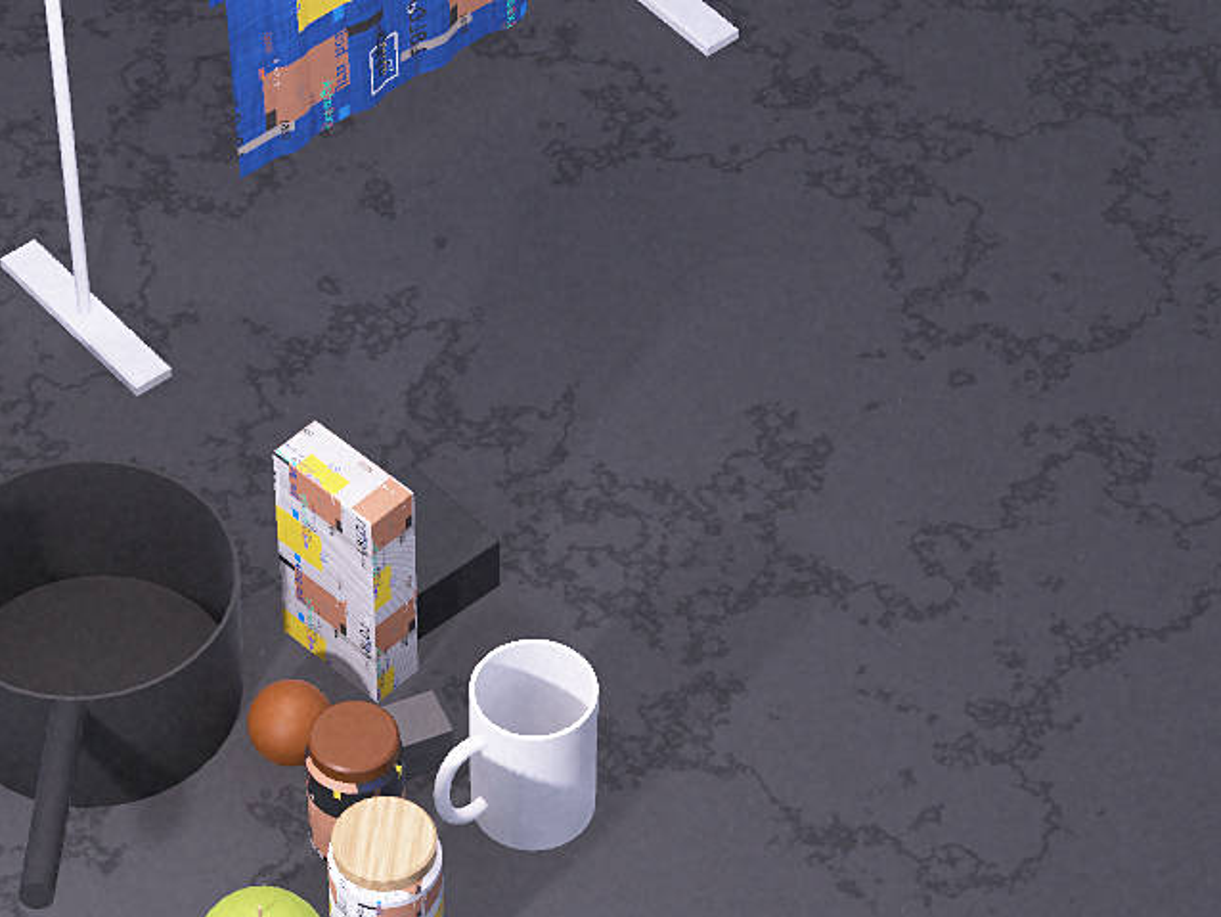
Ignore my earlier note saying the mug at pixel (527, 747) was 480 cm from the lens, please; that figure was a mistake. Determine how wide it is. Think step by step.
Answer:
Distance from the camera ~ 292.7 cm
Edges: (469, 722), (596, 766)
Apparent size = sqrt((596 - 469)**2 + (766 - 722)**2) = 134 px
Focal length ~ 4700 px
Real size = distance from the camera * apparent size / focal length = 292.7 * 134 / 4700 = 8.3 cm
